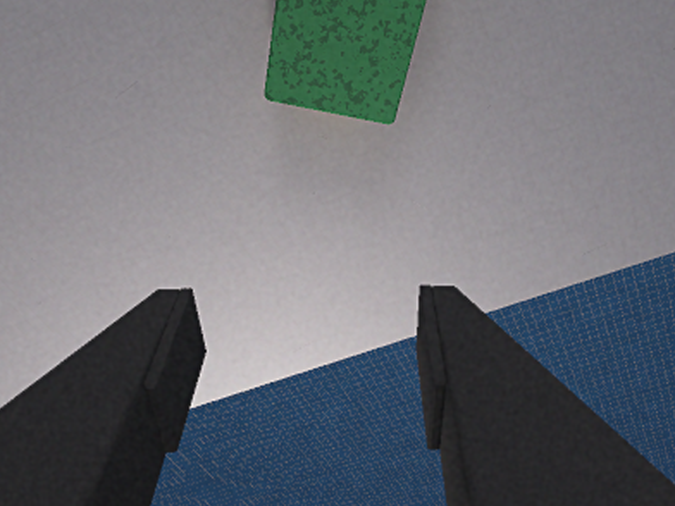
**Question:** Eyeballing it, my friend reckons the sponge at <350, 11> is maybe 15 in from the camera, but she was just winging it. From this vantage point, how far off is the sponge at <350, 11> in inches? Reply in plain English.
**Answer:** 10.9 in or so.

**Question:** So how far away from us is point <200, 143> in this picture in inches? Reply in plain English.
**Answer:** Maybe 14.2 in.

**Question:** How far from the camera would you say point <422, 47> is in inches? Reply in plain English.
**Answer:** 12.7 in.

